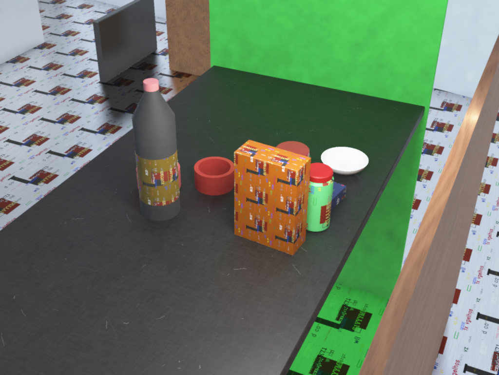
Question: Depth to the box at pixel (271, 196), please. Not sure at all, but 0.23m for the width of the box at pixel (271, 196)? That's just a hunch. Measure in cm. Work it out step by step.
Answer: Physical size ≈ 15.1 cm
Endpoints: (234, 194), (307, 200)
Apparent size = √((307 - 234)² + (200 - 194)²) = 73 px
Focal length ≈ 660 px
Distance = focal length × physical size / apparent size = 660 × 15.1 / 73 = 136.5 cm
